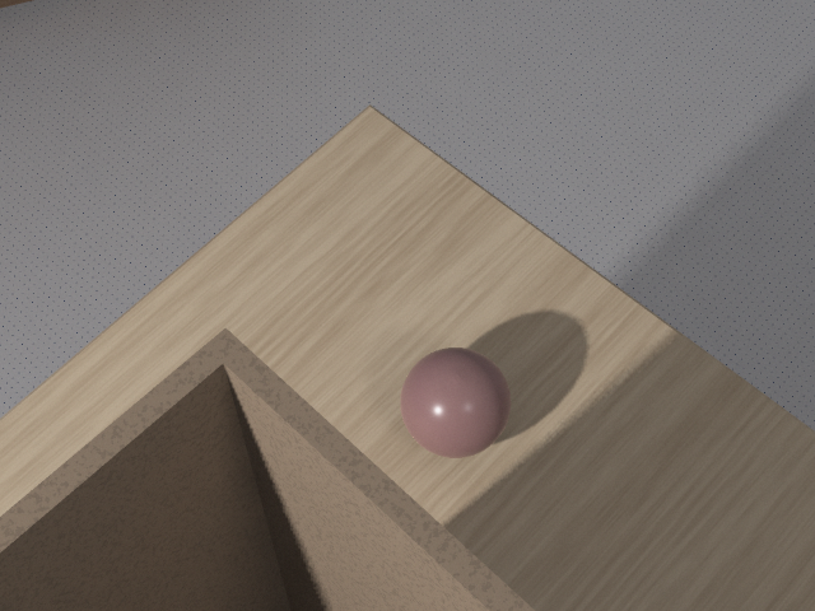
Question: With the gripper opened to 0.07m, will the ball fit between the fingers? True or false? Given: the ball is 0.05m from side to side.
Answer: true

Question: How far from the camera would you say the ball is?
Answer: about 0.61m

